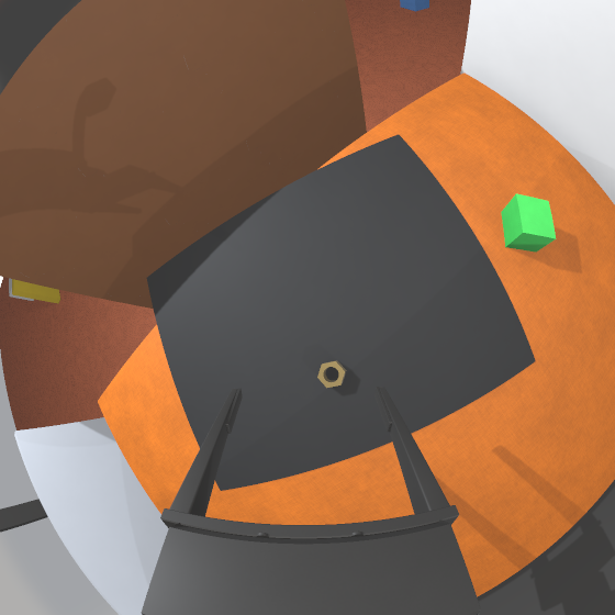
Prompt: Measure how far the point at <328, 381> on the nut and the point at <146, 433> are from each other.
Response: I'd say 306 mm.

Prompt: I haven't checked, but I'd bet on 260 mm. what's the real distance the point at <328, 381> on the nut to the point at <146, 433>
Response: It comes to 306 mm.

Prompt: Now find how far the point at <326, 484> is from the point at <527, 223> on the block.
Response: Just about 364 mm.

